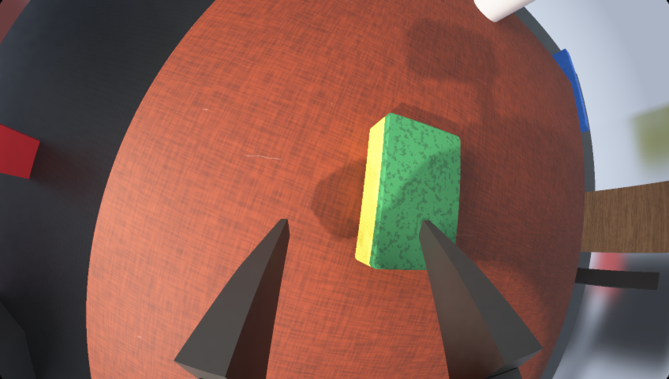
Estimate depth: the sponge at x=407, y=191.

roughly 131 mm

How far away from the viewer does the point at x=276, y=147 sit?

roughly 144 mm

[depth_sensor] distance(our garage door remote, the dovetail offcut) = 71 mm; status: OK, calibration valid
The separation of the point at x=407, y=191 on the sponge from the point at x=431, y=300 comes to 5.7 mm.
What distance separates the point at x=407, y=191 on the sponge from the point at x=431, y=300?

That 5.7 mm doesn't fit this picture. I'd estimate 98 mm.

